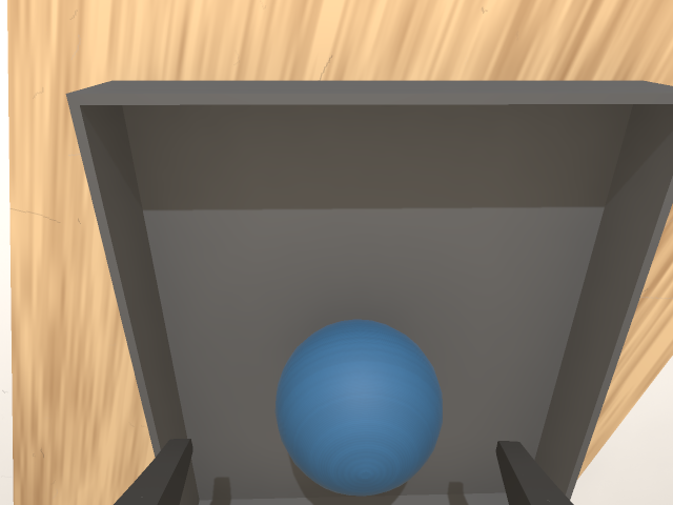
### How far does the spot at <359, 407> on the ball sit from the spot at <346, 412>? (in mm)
4 millimetres

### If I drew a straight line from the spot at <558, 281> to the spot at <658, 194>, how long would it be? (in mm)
49 millimetres

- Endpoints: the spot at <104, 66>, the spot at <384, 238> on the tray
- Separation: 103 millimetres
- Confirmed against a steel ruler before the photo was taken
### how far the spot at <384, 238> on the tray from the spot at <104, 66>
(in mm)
103 millimetres

